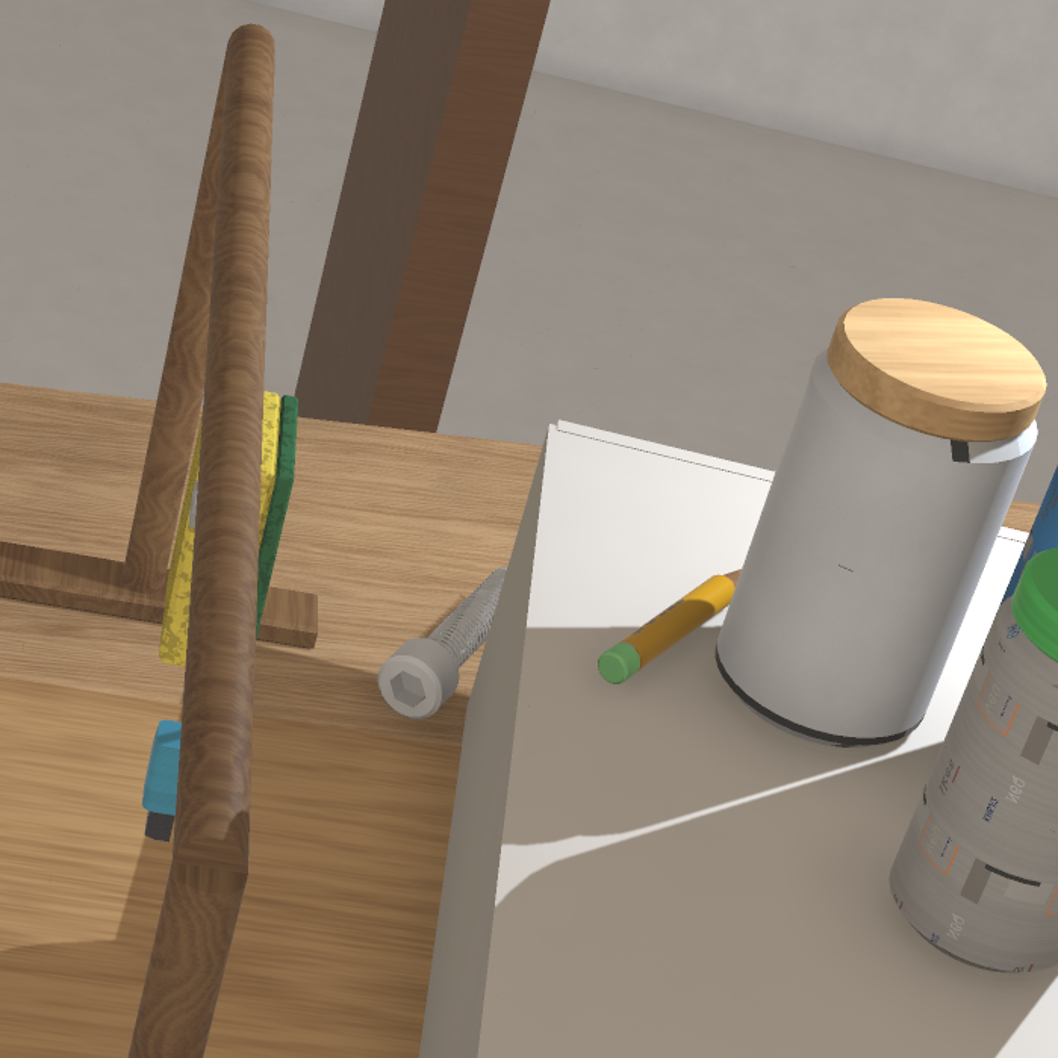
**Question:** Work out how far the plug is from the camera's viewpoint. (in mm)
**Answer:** about 793 millimeters

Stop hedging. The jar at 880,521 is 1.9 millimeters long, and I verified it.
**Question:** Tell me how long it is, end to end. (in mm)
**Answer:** I think there's been a mix-up: it looks like 159 millimeters, not 1.9 millimeters.

